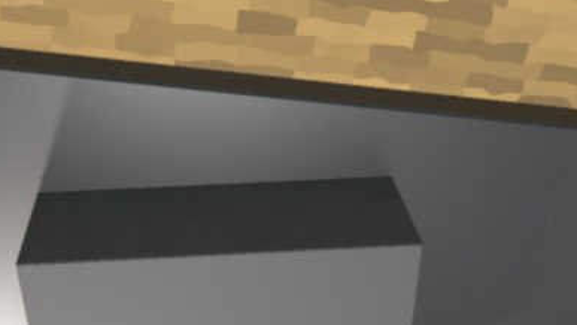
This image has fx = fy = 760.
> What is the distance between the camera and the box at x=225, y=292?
40.6 cm or so.
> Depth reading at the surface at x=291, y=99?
The camera is 43.3 cm from the surface at x=291, y=99.
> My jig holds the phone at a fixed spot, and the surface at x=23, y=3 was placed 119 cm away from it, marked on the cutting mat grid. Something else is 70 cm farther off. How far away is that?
That would be 189 cm.
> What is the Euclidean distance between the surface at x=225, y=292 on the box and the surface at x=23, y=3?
Straight line: 93.4 cm.
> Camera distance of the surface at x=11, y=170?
The camera is 43.2 cm from the surface at x=11, y=170.
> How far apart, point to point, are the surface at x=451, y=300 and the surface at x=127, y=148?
Straight line: 24.1 cm.
